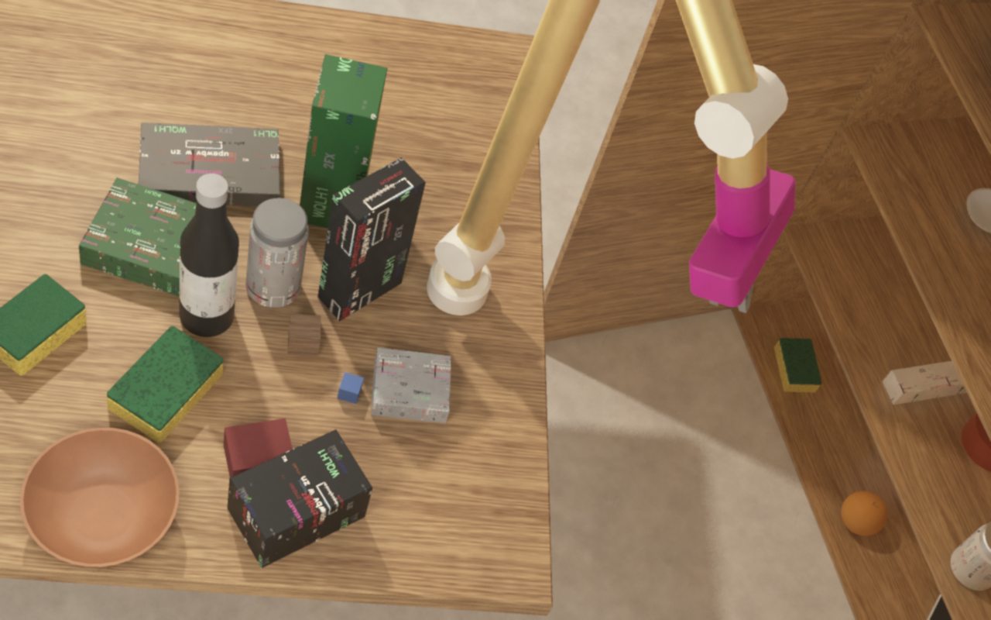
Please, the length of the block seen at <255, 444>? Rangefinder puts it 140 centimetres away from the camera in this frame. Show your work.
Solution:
Distance from the camera ≈ 140.0 cm (as stated)
Endpoints: (224, 452), (290, 439)
Size in the image = √((290 - 224)² + (452 - 439)²) = 67 px
Focal length ≈ 1400 px
Real size = distance from the camera · size in the image / focal length = 140.0 · 67 / 1400 = 6.7 cm
